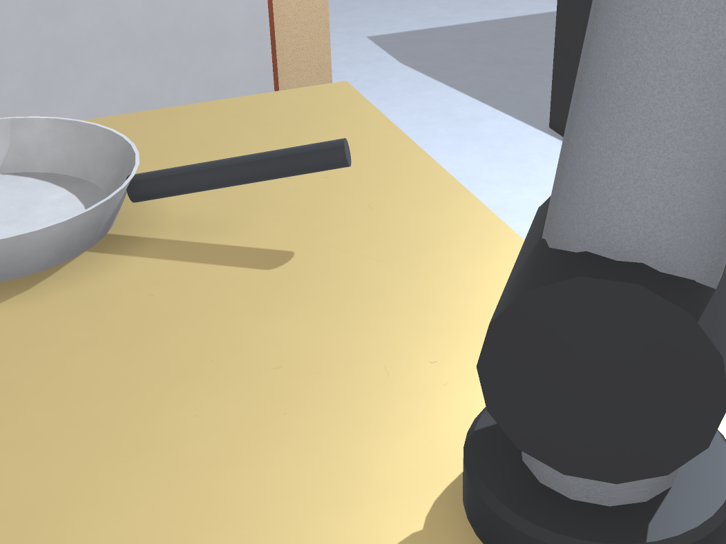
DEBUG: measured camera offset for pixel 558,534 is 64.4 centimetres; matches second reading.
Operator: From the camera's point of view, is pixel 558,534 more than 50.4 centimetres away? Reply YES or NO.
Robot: YES
